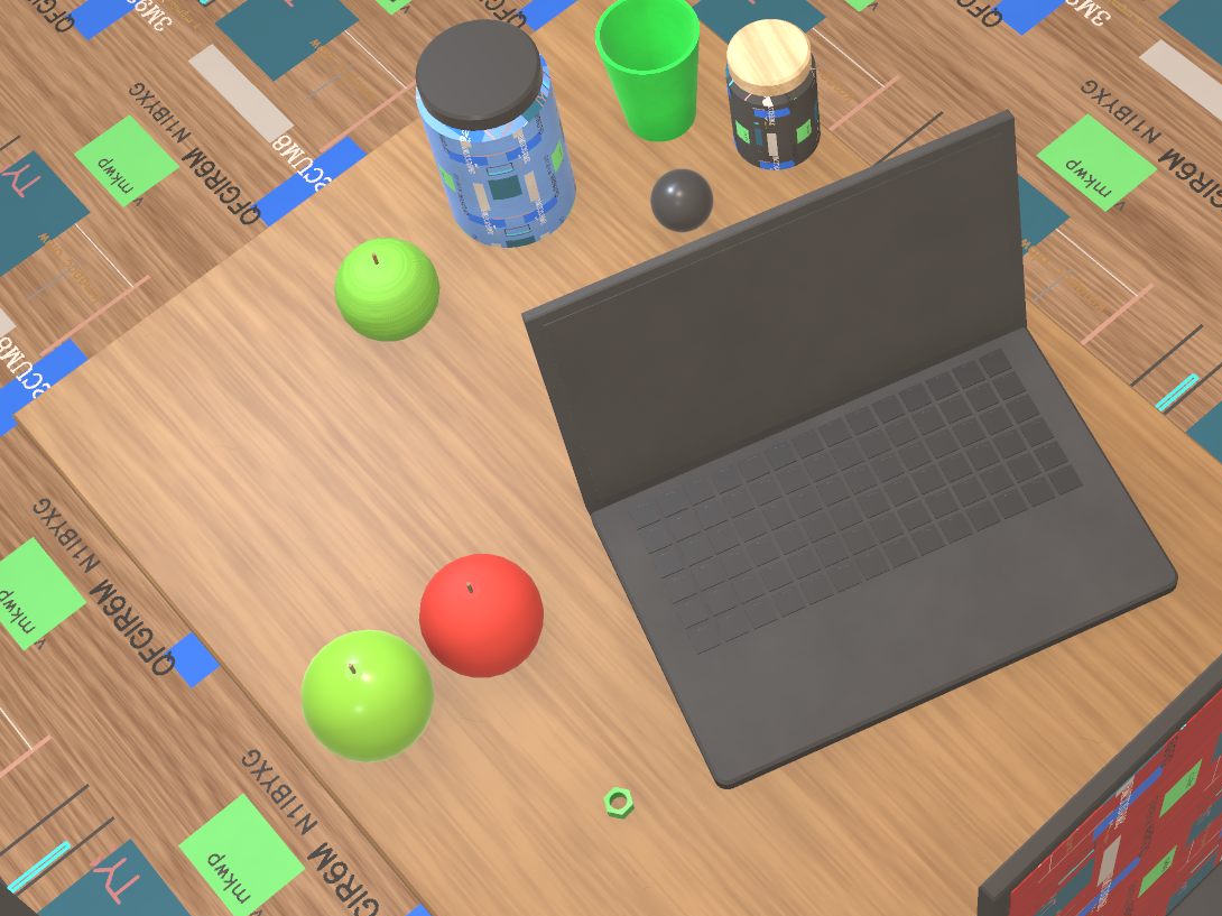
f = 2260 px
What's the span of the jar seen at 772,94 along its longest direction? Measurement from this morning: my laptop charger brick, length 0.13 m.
Approximately 0.11 m
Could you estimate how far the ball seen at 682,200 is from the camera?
Approximately 1.5 m
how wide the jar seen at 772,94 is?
Approximately 0.06 m
